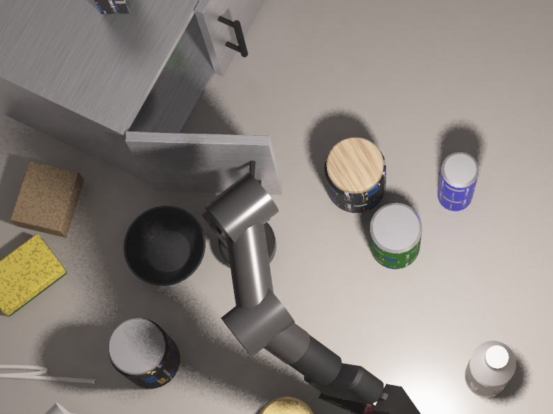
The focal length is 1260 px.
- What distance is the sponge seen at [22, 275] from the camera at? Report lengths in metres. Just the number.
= 1.89
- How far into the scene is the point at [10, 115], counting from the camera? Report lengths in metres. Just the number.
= 1.97
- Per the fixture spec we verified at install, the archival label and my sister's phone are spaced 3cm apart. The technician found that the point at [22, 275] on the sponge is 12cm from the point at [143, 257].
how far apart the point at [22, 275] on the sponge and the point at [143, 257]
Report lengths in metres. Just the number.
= 0.12
